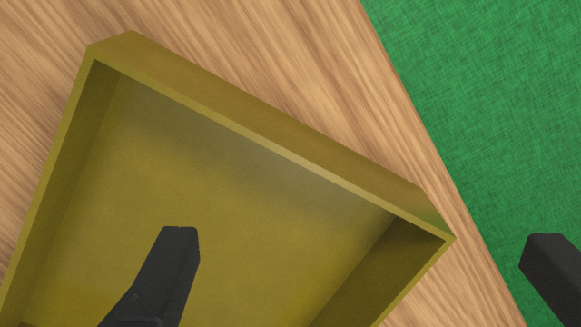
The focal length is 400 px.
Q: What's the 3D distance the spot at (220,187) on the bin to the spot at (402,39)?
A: 28.4 inches
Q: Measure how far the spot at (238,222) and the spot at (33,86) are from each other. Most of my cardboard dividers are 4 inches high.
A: 5.6 inches
